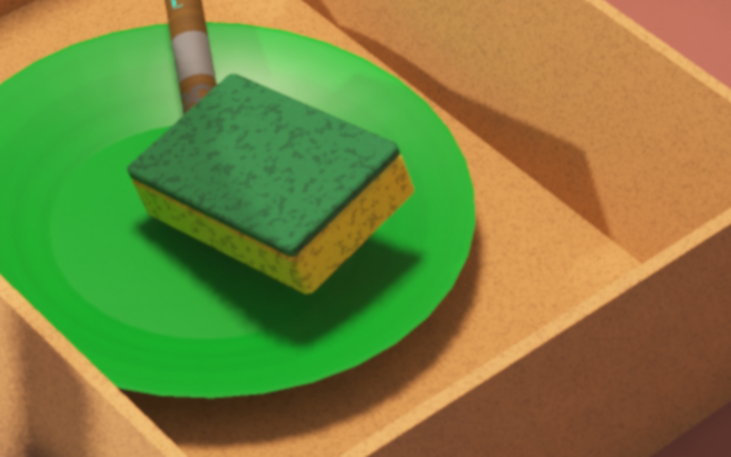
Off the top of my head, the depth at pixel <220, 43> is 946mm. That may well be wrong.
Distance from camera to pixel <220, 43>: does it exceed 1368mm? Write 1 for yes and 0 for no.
0
